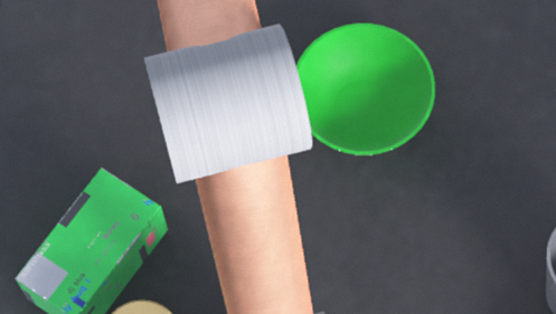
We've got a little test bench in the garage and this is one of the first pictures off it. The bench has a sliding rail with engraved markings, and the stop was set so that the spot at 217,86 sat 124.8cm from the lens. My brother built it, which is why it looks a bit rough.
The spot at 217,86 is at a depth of 124.8cm.
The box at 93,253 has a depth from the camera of 171.9cm.
